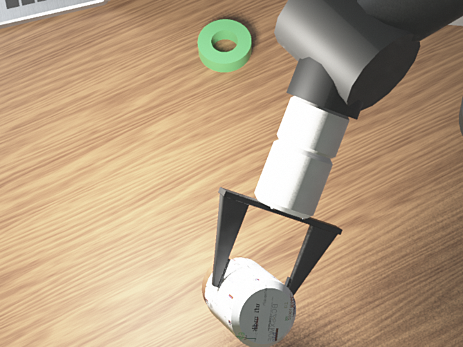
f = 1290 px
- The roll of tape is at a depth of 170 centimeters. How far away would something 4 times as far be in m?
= 6.8
